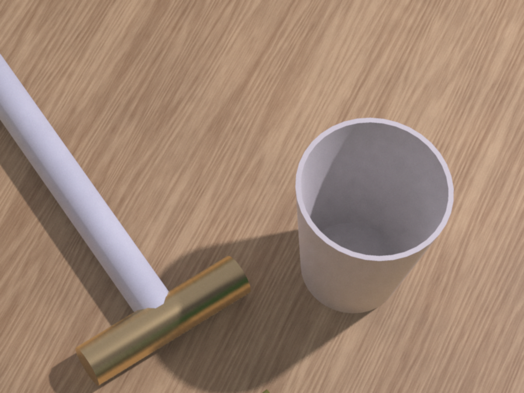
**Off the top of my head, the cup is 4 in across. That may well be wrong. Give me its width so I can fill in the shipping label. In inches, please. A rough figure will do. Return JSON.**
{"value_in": 3}

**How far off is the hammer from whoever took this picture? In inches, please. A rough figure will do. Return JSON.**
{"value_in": 38}

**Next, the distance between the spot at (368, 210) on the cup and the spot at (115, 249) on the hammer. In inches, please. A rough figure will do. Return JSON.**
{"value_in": 6}

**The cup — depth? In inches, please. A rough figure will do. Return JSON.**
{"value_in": 39}

